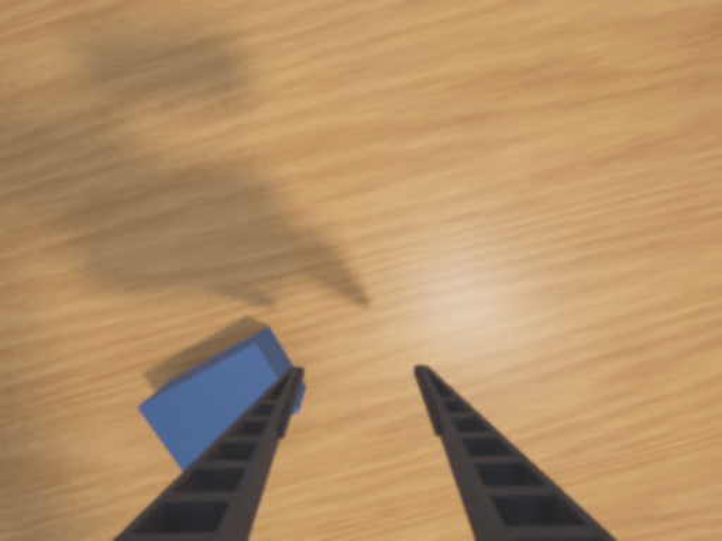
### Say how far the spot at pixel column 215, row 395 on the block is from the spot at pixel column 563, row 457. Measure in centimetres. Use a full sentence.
Measured point to point, the spot at pixel column 215, row 395 on the block and the spot at pixel column 563, row 457 are 21.8 centimetres apart.

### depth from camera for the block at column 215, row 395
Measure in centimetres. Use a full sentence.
The distance from the camera to the block at column 215, row 395 is 17.9 centimetres.

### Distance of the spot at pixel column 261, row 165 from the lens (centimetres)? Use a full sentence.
The camera sees the spot at pixel column 261, row 165 at a depth of 19 centimetres.

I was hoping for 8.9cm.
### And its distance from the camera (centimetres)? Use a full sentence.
Measured from the camera, the spot at pixel column 261, row 165 is 19 centimetres away.

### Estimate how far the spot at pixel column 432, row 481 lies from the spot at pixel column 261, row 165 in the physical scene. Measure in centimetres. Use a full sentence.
The vector from the spot at pixel column 261, row 165 to the spot at pixel column 432, row 481 has a length of 22.2 centimetres.

